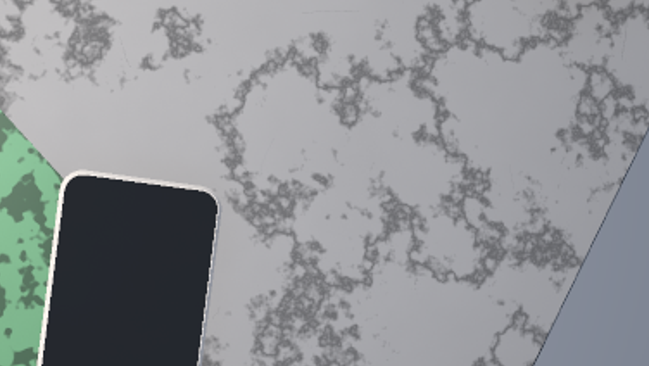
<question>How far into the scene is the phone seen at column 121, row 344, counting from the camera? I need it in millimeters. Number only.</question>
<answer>325</answer>
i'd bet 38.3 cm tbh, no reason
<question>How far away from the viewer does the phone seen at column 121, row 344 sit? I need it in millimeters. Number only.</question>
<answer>325</answer>
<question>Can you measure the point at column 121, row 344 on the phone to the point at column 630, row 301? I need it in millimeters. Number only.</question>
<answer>1107</answer>
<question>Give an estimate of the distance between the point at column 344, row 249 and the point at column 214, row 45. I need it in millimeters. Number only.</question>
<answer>107</answer>
